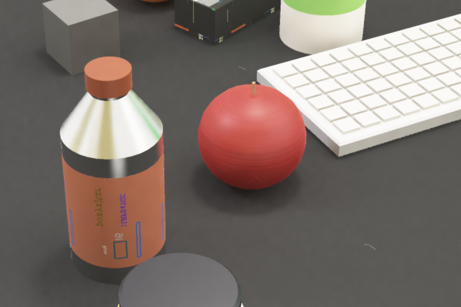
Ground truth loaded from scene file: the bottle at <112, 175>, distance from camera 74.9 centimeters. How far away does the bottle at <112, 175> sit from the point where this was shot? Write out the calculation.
Depth = 74.9 cm (your figure)
No estimate is needed, so the answer is 74.9 cm.
